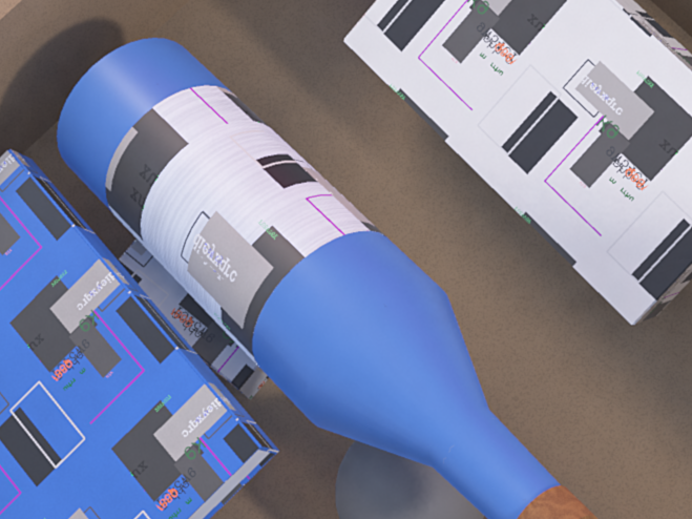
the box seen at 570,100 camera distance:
83.9 centimetres
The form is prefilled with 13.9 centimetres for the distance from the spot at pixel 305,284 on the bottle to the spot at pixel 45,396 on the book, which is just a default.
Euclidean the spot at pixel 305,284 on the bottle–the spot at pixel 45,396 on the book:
14.3 centimetres
